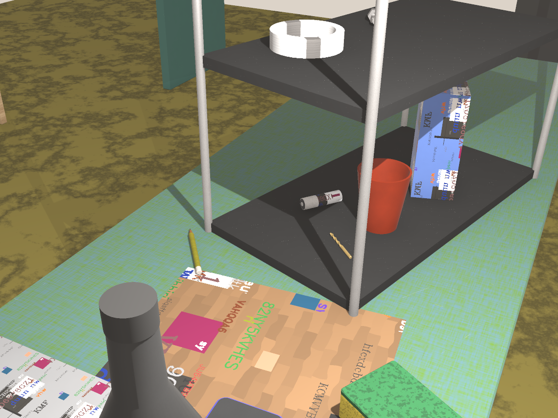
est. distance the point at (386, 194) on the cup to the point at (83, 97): 312 centimetres
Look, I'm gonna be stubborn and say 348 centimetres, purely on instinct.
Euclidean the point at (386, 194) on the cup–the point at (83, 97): 312 centimetres
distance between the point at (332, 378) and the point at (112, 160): 244 centimetres
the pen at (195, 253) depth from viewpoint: 88 centimetres
